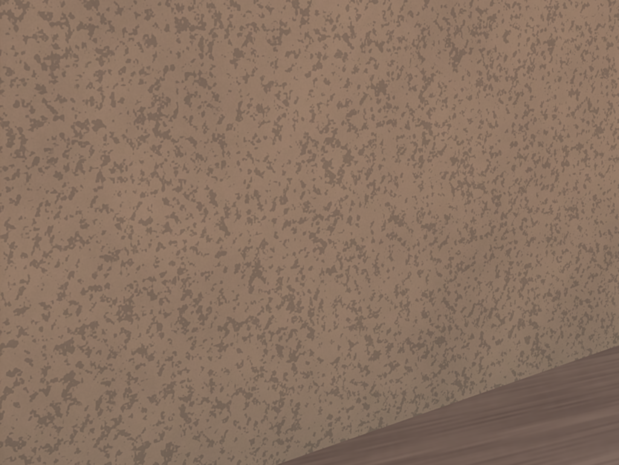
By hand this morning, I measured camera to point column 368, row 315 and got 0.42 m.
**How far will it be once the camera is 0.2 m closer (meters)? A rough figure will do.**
0.22 m

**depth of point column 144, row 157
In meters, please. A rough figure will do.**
0.35 m

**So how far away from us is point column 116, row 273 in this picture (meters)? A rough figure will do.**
0.35 m

